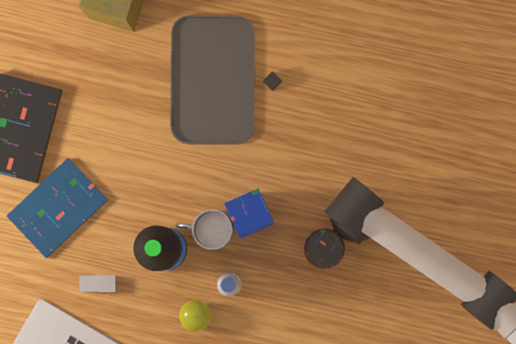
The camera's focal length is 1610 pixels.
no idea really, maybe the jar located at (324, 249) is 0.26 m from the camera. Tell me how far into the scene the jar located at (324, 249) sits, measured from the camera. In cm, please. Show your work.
Actual span ≈ 8.0 cm
Endpoints: (306, 239), (342, 257)
Span in pixels = √((342 - 306)² + (257 - 239)²) = 40 px
Distance = focal length × actual span / span in pixels = 1610 × 8.0 / 40 = 322.0 cm
